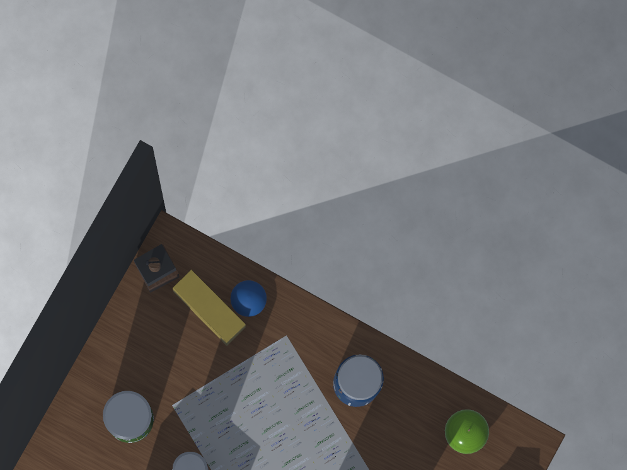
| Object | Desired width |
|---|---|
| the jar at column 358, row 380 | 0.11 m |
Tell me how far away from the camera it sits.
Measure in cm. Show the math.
Actual span: about 7.2 cm
Edge pixels: (337, 370), (379, 391)
Span in the image = sqrt((379 - 337)^2 + (391 - 370)^2) = 47 px
Focal length: about 2530 px
Depth = focal length * actual span / span in the image = 2530 * 7.2 / 47 = 387.6 cm
